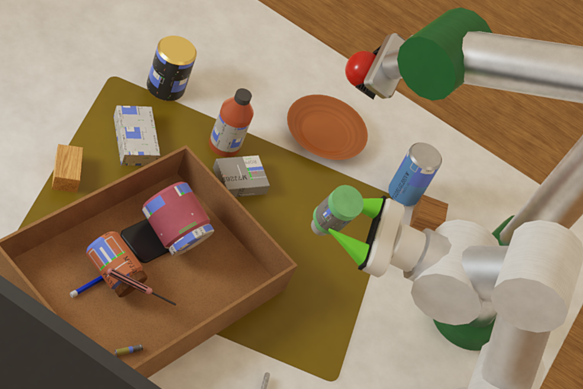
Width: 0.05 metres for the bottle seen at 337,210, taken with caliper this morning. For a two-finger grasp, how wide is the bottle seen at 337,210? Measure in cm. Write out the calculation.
Actual size = 5.0 cm, as given
No estimate is needed, so the answer is 5.0 cm.
